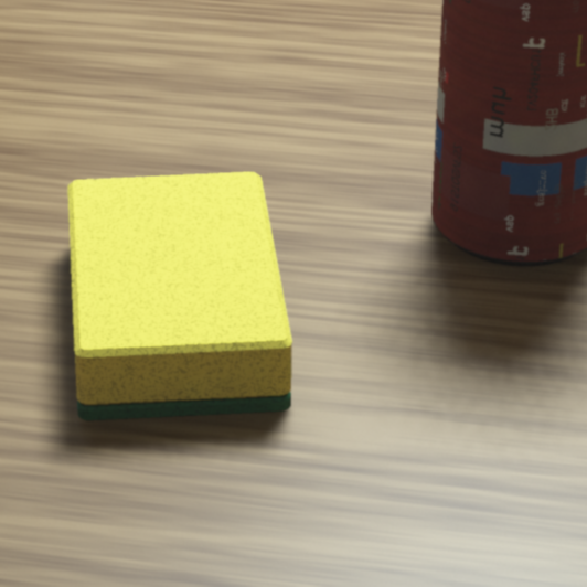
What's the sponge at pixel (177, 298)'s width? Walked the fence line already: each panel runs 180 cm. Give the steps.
Depth ≈ 76.0 cm
Opposite edges: (73, 300), (281, 291)
Apparent size = √((281 - 73)² + (300 - 291)²) = 208 px
Focal length ≈ 2190 px
True size = depth · apparent size / focal length = 76.0 · 208 / 2190 = 7.2 cm
